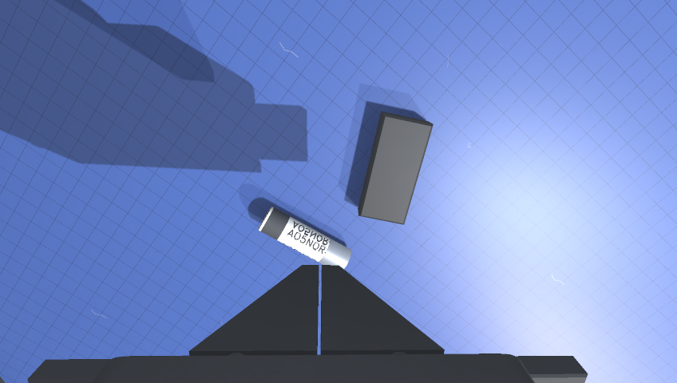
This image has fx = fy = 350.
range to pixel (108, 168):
0.185 m
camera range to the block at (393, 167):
0.169 m
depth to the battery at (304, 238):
0.182 m
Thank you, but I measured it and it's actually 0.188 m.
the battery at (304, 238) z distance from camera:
0.188 m
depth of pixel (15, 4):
0.166 m
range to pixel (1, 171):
0.193 m
